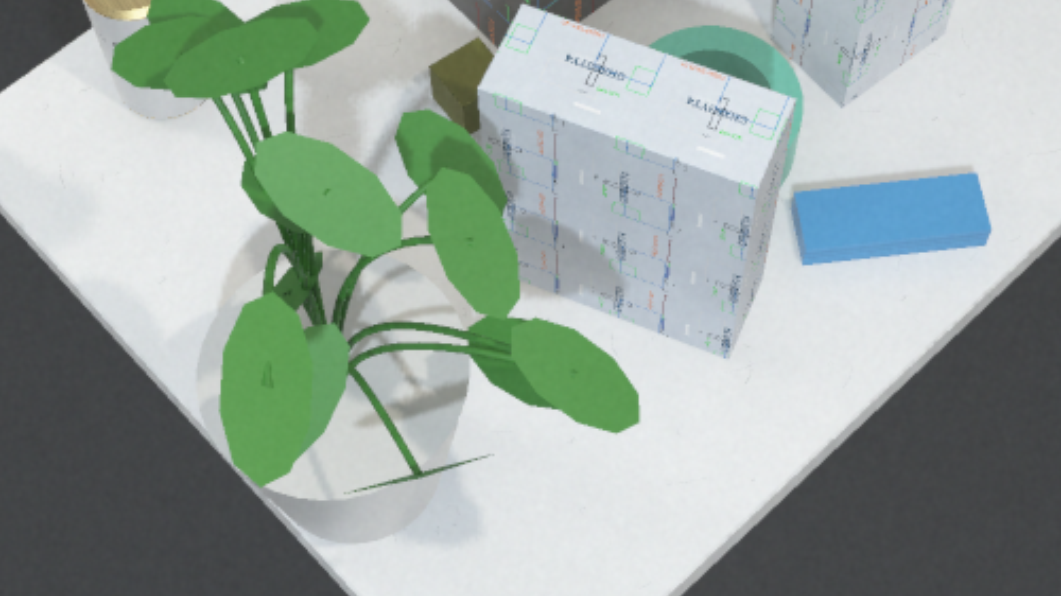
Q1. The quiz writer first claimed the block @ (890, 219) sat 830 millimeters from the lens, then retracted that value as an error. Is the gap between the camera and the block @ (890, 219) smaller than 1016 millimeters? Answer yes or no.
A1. No.

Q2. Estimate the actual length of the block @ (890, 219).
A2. The longest visible dimension of the block @ (890, 219) is 118 millimeters.

